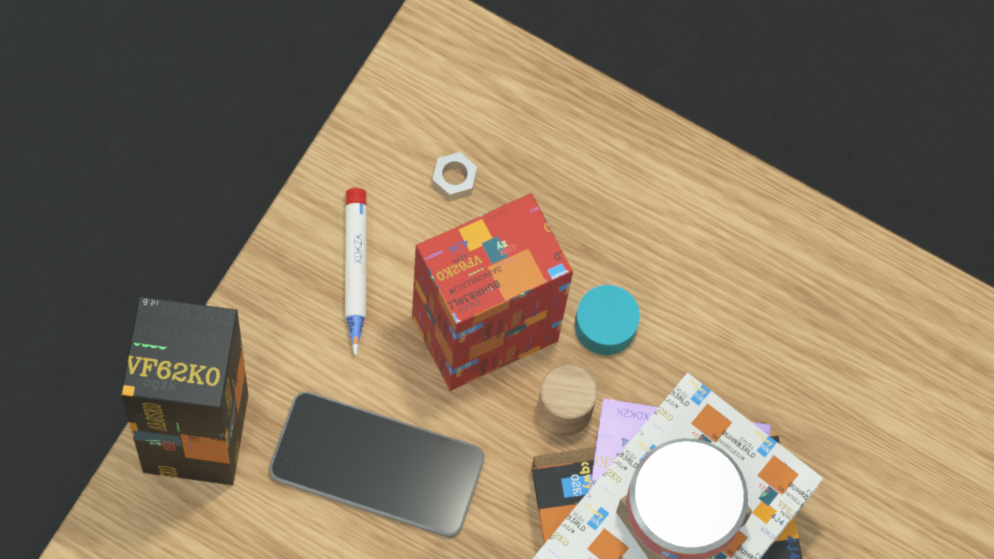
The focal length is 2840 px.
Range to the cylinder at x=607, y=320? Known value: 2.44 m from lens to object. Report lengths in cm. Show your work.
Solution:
Distance = 244.0 cm, as given
So the depth is 244.0 cm.
